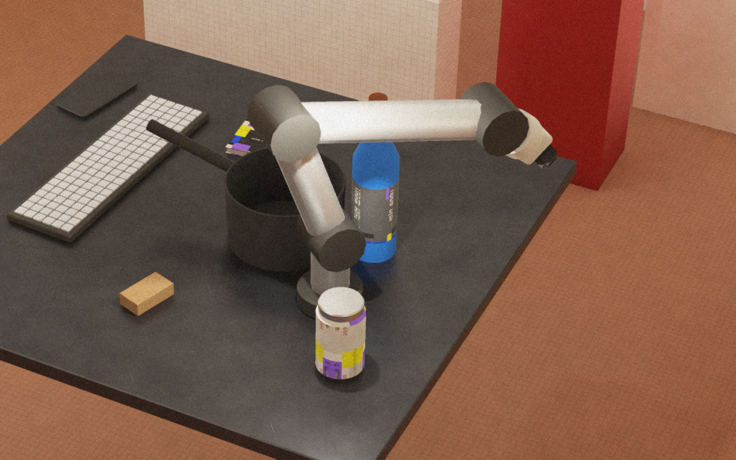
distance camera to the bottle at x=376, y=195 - 294 cm
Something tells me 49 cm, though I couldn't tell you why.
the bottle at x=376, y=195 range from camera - 294 cm
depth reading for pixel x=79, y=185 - 314 cm
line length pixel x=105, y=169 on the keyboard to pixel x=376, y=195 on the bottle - 53 cm
